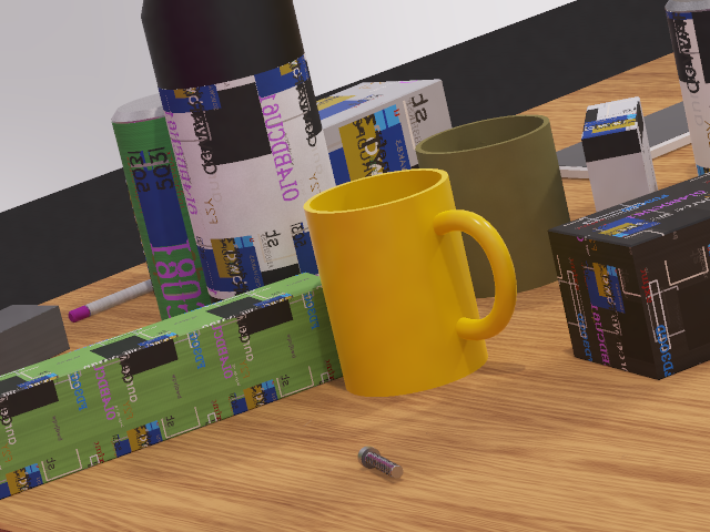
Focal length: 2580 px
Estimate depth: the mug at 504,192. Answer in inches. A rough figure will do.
52 inches
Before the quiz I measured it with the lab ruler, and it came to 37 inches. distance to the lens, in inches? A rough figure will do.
37 inches
